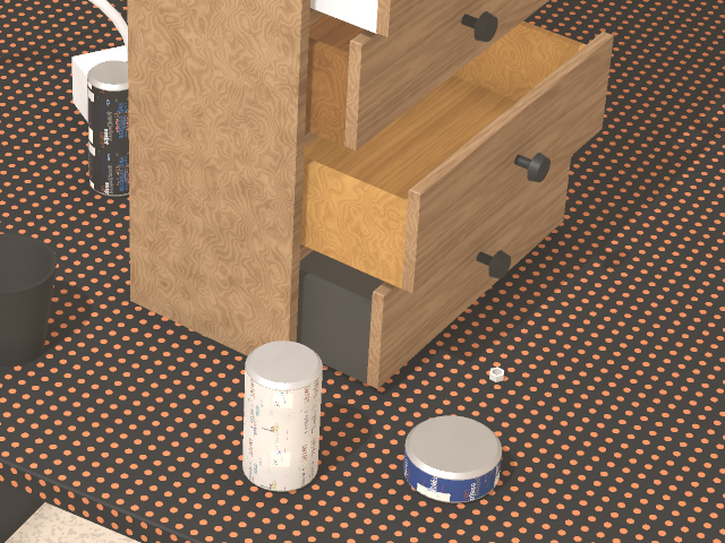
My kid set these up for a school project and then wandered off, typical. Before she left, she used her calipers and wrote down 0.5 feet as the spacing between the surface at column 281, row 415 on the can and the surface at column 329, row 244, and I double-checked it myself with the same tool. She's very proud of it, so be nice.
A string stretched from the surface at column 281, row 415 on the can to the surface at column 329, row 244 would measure 0.5 feet.
